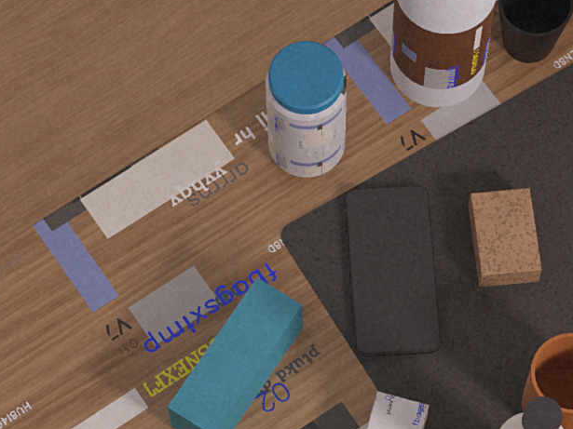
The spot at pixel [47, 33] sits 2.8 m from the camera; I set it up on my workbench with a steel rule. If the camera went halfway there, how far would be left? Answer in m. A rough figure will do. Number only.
1.4
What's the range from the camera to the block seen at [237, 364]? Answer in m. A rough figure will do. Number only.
1.9
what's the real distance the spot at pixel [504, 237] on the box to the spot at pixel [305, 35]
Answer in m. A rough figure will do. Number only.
0.9
